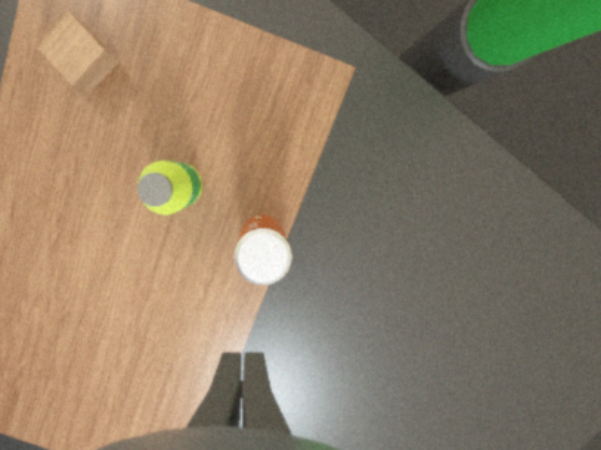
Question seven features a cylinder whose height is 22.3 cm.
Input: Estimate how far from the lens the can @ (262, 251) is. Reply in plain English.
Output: The camera depth at the can @ (262, 251) is 40.1 cm.
